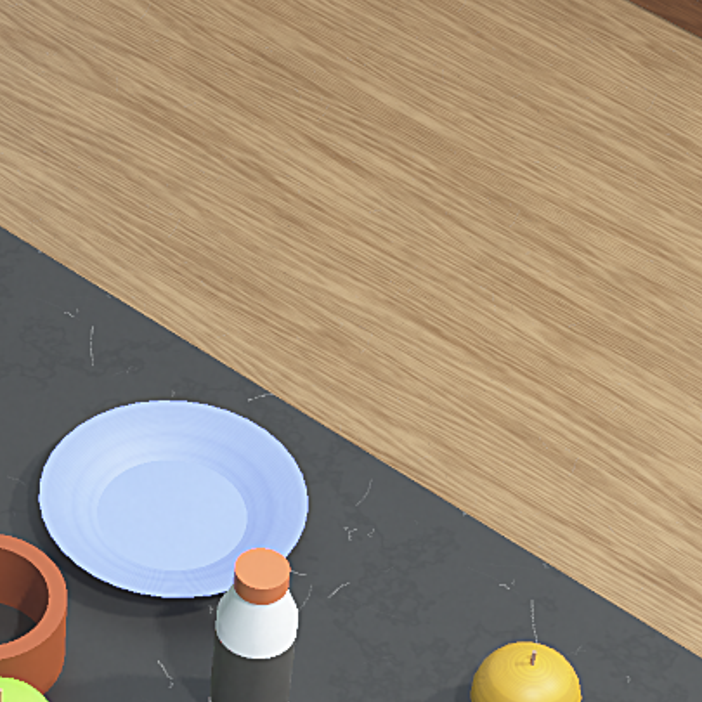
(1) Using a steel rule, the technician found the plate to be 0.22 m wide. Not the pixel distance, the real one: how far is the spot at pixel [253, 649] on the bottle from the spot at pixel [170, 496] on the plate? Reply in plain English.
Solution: I get 0.28 m.
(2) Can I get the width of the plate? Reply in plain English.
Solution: You said it's 0.22 m.
